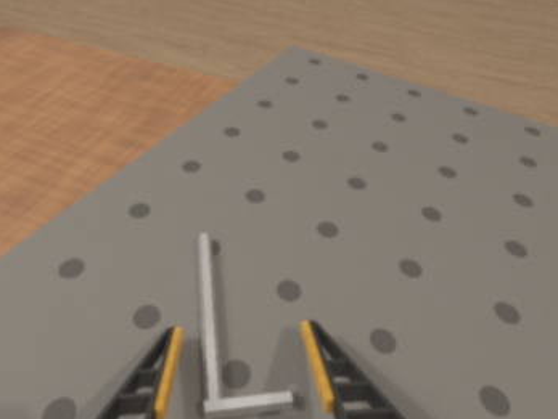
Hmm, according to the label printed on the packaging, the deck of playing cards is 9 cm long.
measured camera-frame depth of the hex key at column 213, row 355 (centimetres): 13
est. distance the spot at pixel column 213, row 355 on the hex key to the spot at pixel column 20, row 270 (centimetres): 9
